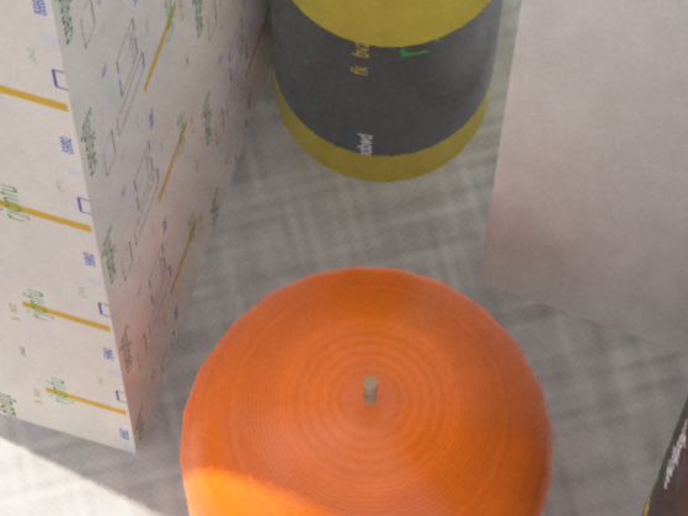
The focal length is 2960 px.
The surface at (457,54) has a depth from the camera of 0.602m.
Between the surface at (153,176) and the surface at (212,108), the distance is 0.05m.
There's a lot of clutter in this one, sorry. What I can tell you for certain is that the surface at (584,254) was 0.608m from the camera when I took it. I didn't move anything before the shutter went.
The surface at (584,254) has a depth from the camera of 0.608m.
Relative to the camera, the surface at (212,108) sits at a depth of 0.596m.
